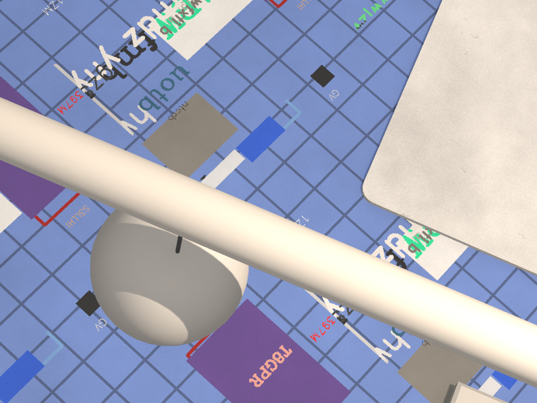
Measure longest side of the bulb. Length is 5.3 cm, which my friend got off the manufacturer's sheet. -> 5.3 cm
